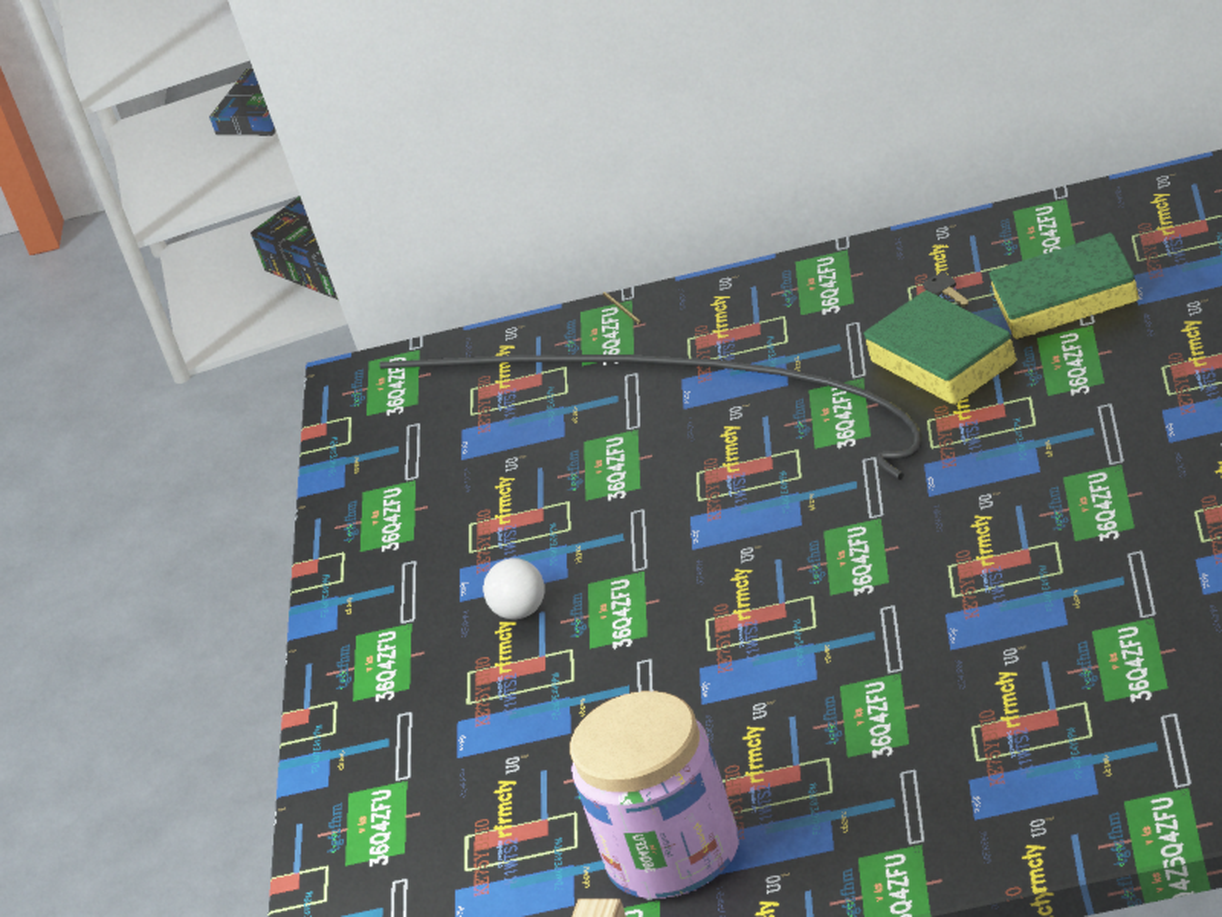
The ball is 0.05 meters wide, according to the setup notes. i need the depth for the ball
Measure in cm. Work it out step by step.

Actual size = 5.0 cm (as stated)
Edges: (484, 588), (543, 588)
Size in the image = 543 - 484 = 59 px
Focal length ≈ 4060 px
Depth = focal length * actual size / size in the image = 4060 * 5.0 / 59 = 344.1 cm
